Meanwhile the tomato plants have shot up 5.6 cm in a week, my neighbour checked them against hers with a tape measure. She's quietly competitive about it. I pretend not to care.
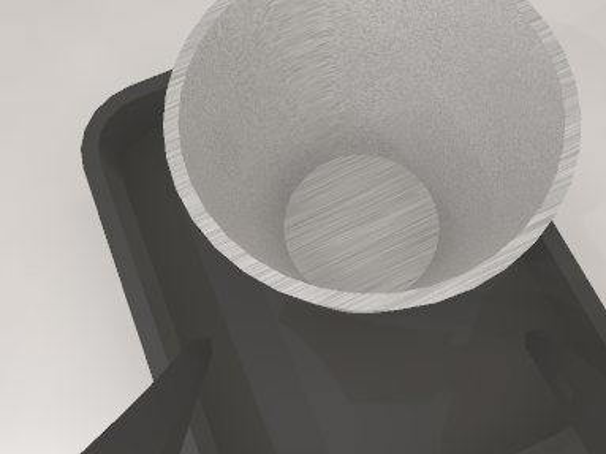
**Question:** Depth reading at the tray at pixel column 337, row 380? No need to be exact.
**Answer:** The camera is 17 cm from the tray at pixel column 337, row 380.

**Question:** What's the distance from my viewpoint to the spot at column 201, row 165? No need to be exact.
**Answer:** It's about 12 cm away.

